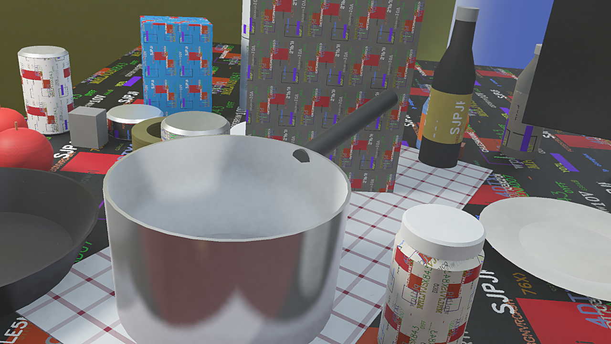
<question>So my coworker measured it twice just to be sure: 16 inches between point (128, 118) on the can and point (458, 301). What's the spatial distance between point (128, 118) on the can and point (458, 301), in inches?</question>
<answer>16</answer>
